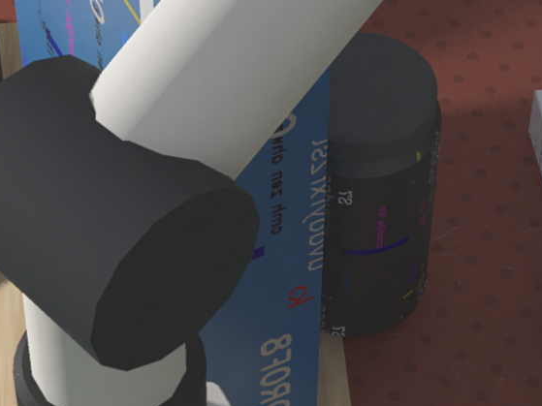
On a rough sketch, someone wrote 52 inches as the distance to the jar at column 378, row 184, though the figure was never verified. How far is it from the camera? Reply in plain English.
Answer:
Close to 37.3 inches.
